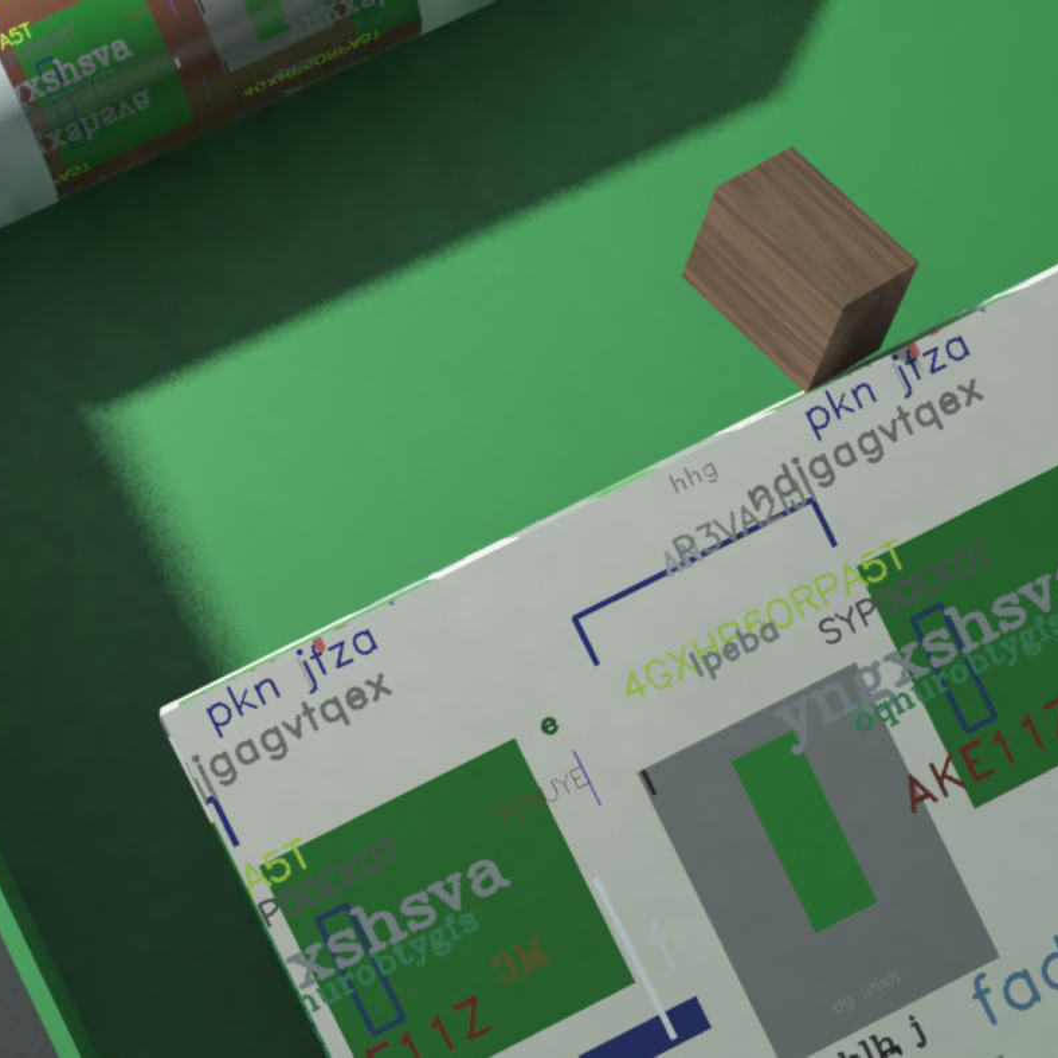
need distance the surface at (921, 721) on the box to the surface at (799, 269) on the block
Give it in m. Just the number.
0.112
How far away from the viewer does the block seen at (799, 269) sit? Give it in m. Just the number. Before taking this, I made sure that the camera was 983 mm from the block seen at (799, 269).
0.983
